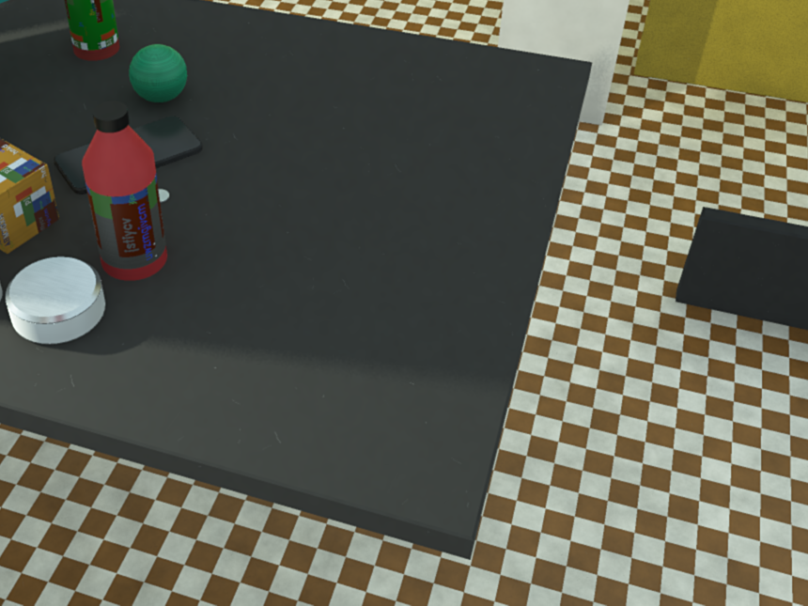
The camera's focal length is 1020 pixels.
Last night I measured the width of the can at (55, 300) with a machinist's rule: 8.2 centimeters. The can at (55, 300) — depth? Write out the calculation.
True span ≈ 8.2 cm (from the question)
Edges: (9, 312), (101, 289)
Apparent span = √((101 − 9)² + (312 − 289)²) = 95 px
Depth = focal length × true span ÷ apparent span = 1020 × 8.2 ÷ 95 = 88.0 cm
